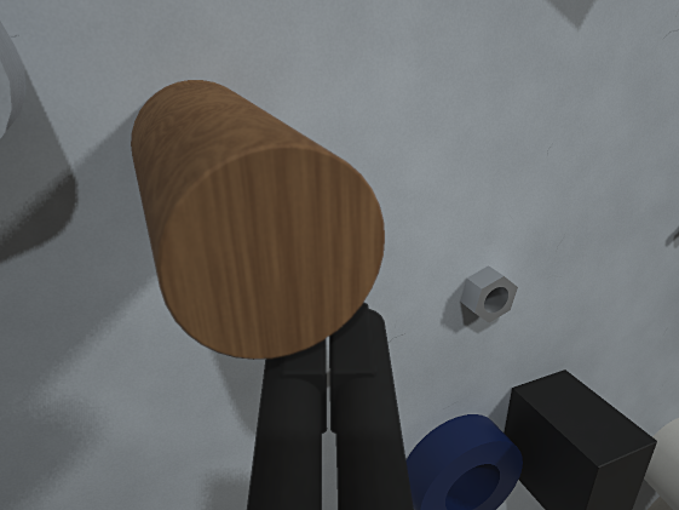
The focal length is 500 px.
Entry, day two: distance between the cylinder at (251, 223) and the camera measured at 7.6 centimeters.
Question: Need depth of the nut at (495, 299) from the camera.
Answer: 21.9 centimeters.

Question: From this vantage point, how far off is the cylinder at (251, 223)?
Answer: 7.6 centimeters.

